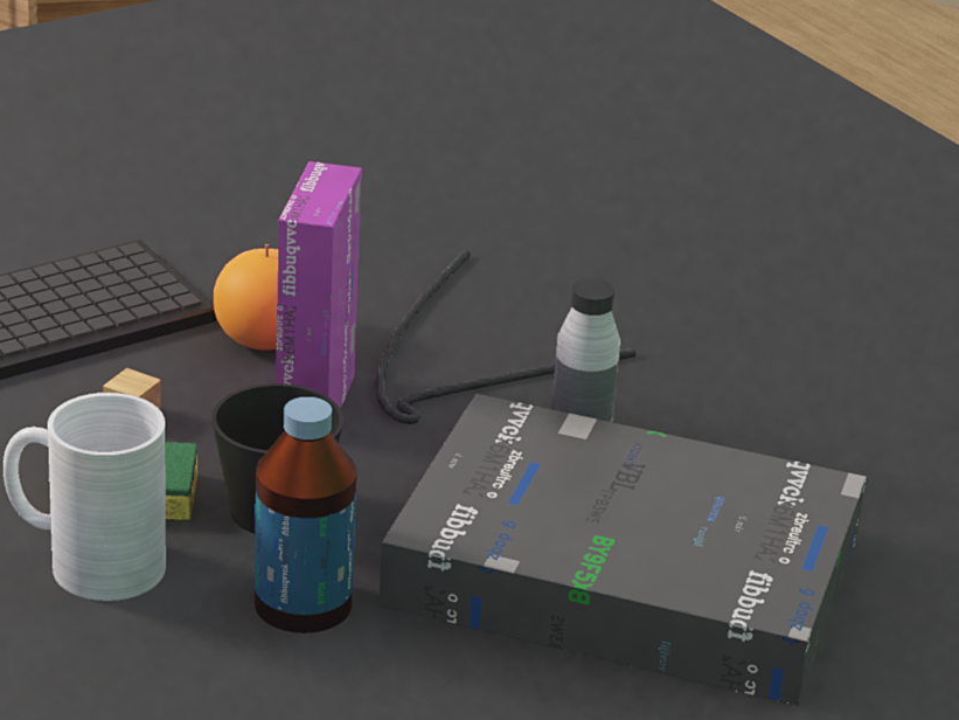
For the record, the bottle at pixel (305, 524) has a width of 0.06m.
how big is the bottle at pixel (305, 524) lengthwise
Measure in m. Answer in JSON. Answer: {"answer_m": 0.15}
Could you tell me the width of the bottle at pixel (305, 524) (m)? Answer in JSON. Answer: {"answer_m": 0.06}
